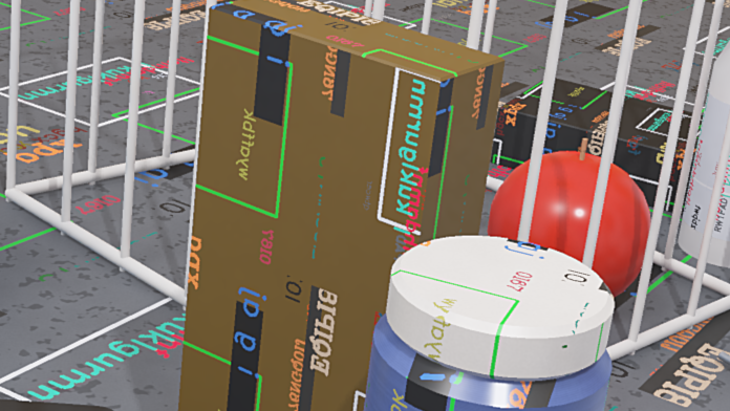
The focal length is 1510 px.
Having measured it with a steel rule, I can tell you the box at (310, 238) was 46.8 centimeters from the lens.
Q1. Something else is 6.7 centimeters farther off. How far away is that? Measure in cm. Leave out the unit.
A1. 53.5

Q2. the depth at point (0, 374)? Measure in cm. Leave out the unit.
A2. 61

